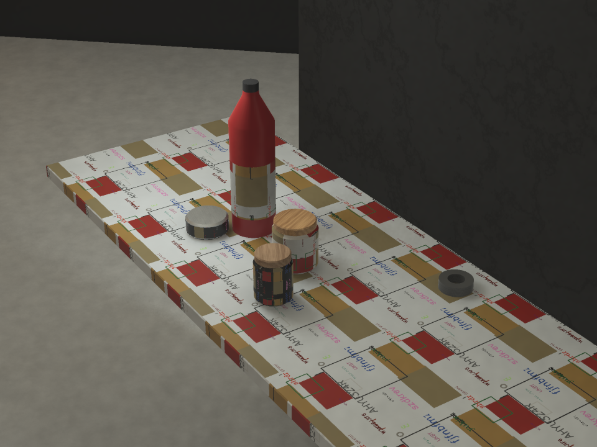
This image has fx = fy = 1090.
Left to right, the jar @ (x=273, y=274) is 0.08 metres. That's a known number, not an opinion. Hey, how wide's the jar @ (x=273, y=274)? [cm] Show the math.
Real span ≈ 8.0 cm (your figure)
Answer: 8.0 cm
